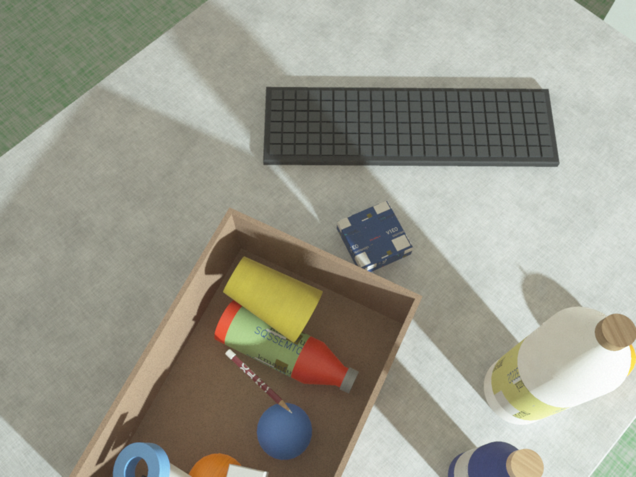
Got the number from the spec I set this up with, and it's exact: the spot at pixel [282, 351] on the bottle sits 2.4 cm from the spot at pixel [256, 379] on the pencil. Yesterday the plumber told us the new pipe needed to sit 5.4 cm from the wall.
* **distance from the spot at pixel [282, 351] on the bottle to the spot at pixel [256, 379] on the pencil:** 2.4 cm
